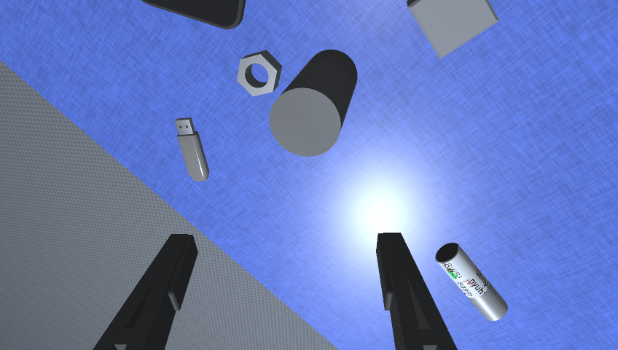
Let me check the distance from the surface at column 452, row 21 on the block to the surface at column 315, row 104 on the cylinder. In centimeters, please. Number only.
8.9
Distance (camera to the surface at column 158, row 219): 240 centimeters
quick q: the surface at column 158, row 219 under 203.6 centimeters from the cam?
No.
